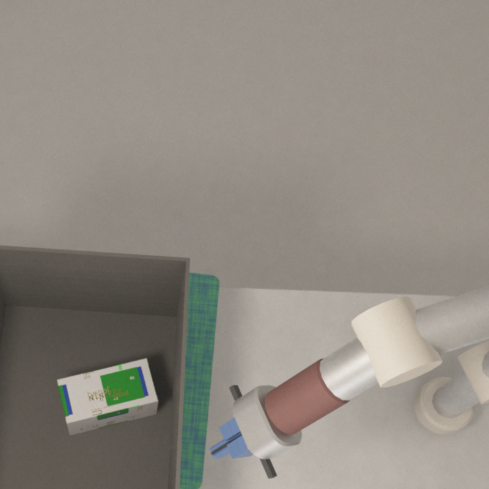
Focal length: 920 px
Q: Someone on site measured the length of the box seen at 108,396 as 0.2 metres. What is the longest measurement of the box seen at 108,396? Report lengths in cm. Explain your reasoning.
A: Physical size = 20.0 cm, as given
So the length is 20.0 cm.
